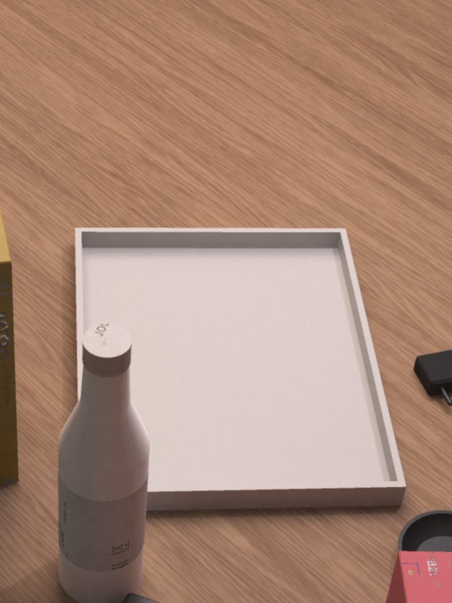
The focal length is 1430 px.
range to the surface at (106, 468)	35.8 in.
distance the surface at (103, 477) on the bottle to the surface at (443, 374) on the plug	14.7 in.
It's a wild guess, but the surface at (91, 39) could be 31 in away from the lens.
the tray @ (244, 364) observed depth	46.8 in.
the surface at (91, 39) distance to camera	60.9 in.
